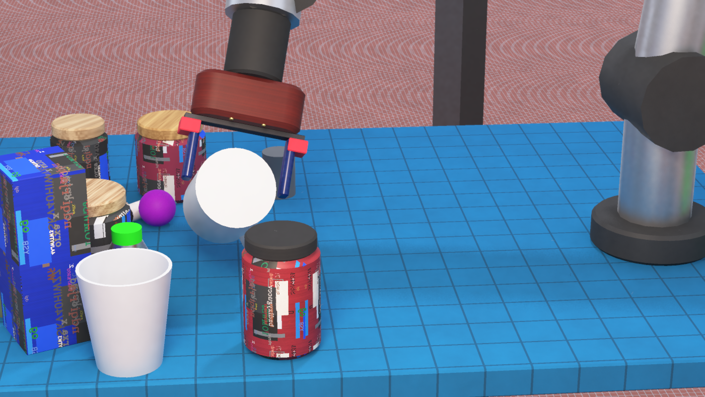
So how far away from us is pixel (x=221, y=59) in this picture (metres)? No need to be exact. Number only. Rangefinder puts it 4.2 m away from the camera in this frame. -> 4.2
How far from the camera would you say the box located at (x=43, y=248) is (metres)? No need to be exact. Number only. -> 1.2
